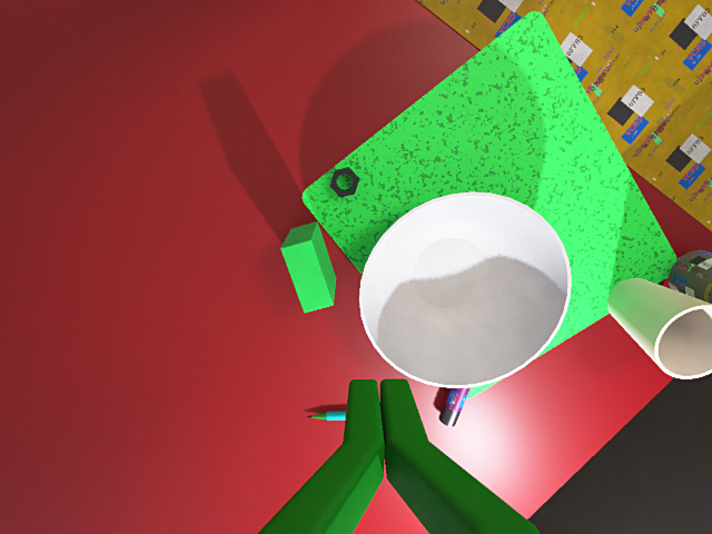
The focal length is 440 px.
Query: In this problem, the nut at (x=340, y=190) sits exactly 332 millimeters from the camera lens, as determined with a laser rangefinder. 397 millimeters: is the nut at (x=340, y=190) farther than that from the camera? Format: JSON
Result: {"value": false}
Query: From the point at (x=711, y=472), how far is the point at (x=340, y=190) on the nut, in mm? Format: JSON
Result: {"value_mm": 511}
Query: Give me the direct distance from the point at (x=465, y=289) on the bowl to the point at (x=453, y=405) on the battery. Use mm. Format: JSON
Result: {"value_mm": 106}
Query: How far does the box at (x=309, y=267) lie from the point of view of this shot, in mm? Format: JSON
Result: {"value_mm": 303}
